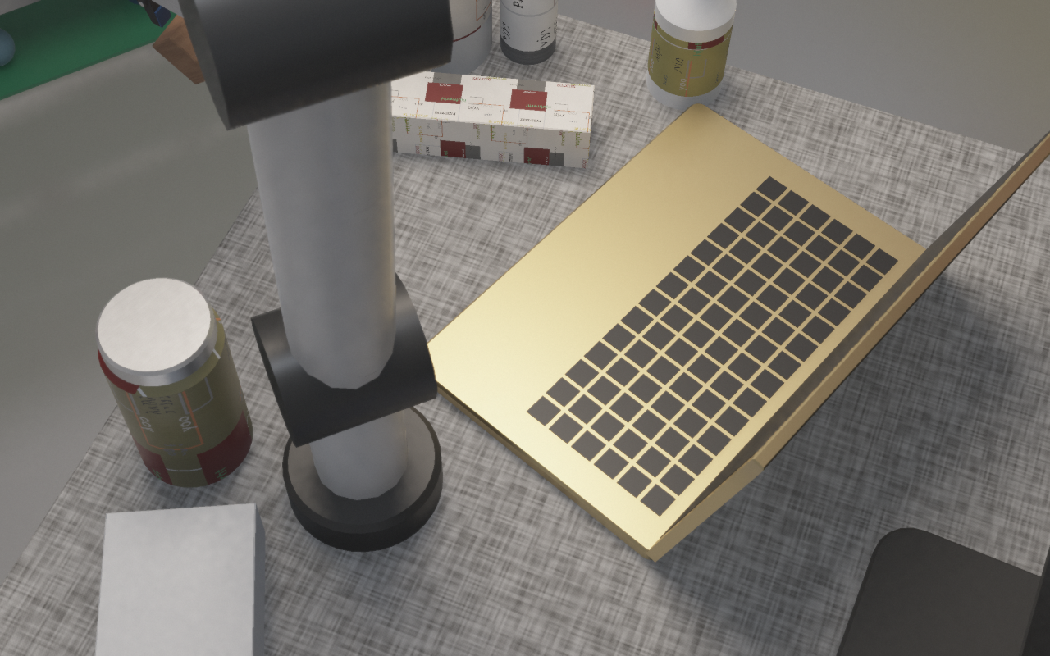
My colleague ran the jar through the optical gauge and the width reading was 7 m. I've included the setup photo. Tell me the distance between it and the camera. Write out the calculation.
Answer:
7 m can't be right, so I'll go by the picture.
Real size ≈ 6.9 cm
Edges: (116, 400), (233, 364)
Size in the image = √((233 - 116)² + (400 - 364)²) = 122 px
Focal length ≈ 1450 px
Depth = focal length × real size / size in the image = 1450 × 6.9 / 122 = 82.0 cm
